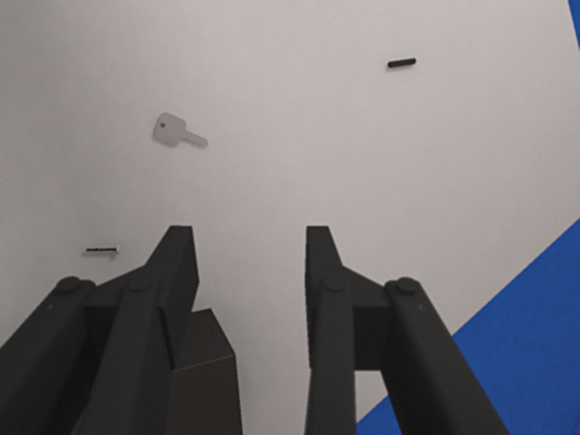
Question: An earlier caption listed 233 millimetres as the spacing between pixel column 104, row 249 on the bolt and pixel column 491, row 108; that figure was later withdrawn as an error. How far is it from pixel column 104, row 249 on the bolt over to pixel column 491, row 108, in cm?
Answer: A straight line from pixel column 104, row 249 on the bolt to pixel column 491, row 108 would be 42.4 cm long.

